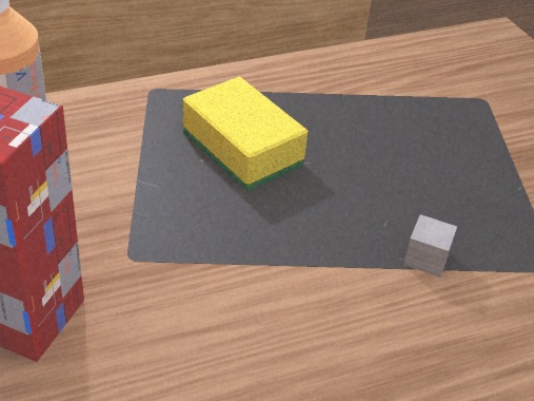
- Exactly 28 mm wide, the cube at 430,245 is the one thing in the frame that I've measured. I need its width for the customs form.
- 28 mm
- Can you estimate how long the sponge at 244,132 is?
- 101 mm
